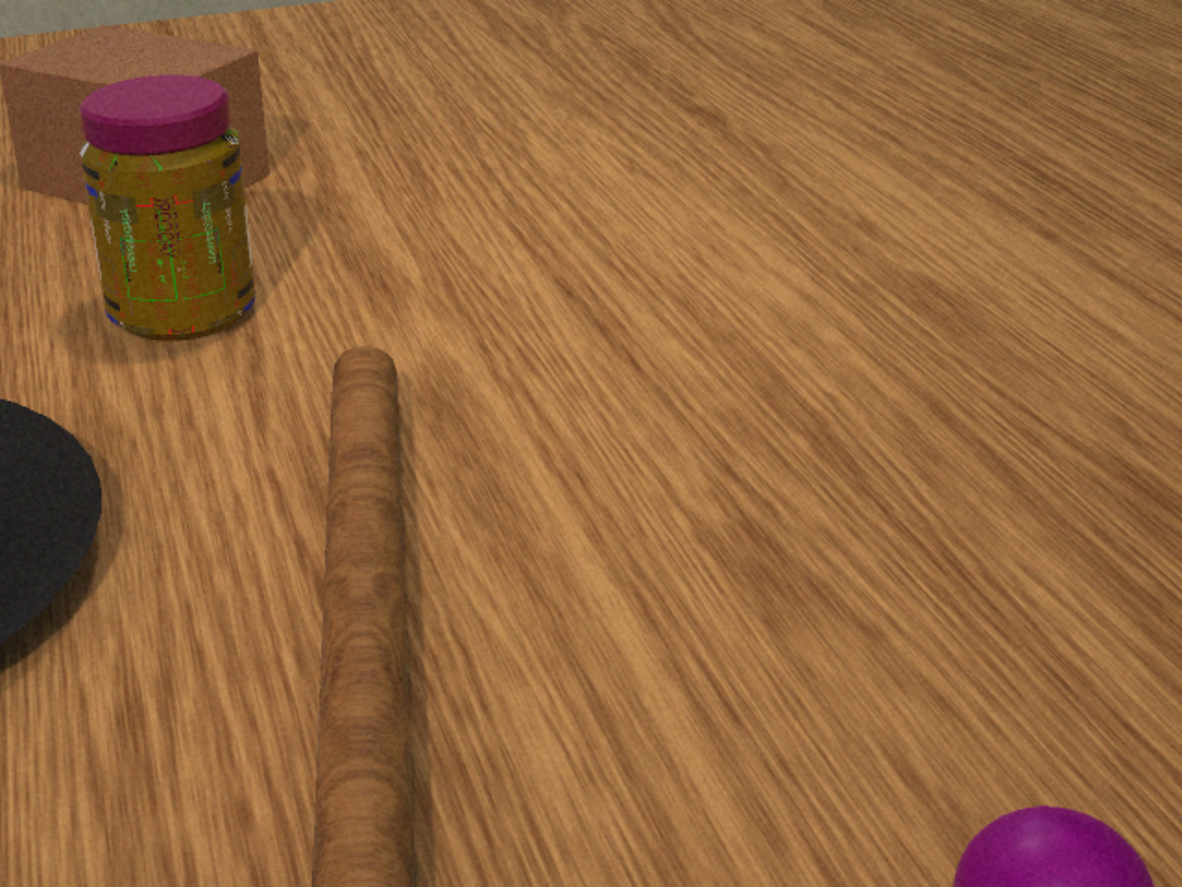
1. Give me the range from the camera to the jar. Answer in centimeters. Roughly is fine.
62
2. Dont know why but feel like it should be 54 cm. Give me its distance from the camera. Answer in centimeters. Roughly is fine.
62
